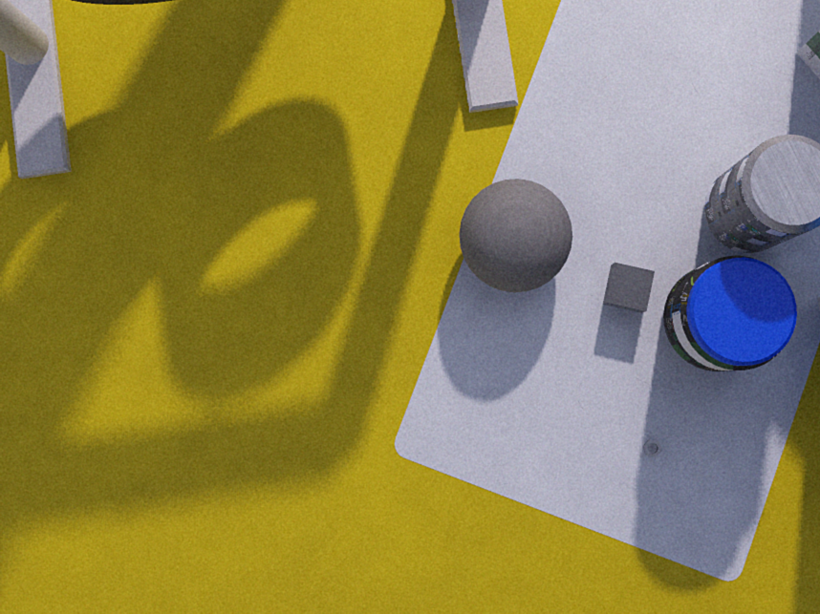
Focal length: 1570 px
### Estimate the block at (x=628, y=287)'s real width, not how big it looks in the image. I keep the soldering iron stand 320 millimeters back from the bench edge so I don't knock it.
26 millimeters

